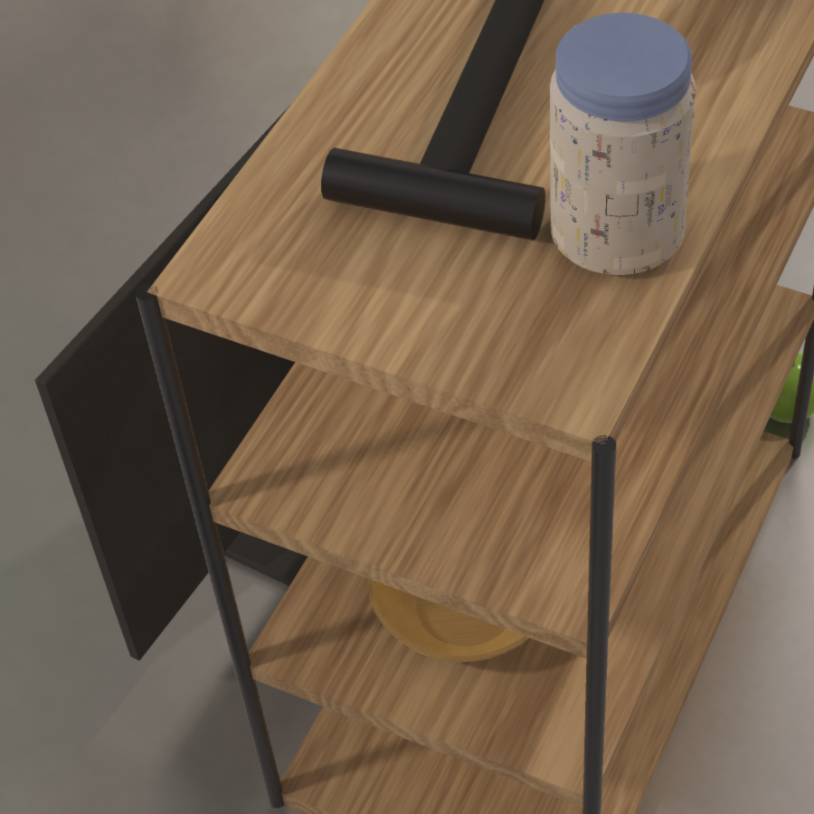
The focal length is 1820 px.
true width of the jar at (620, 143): 2.6in
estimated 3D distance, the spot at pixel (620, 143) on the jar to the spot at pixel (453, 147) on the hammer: 5in
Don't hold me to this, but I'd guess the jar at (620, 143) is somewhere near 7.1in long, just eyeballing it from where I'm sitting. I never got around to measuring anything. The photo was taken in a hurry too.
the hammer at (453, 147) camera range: 36.3in
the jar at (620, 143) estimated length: 5in
